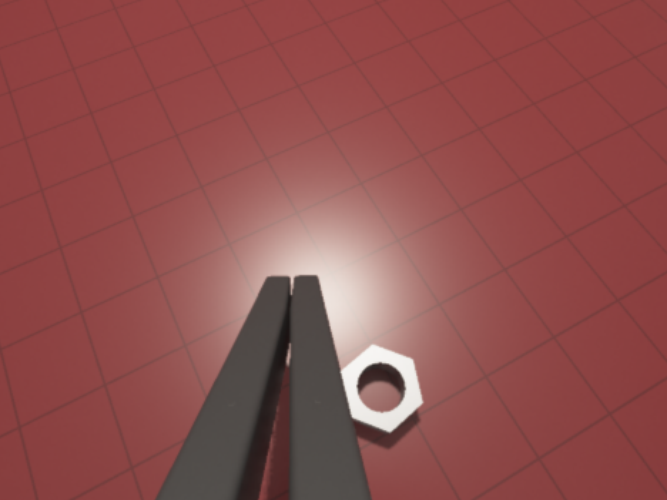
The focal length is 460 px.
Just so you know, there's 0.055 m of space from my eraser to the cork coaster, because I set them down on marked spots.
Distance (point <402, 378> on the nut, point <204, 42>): 0.197 m
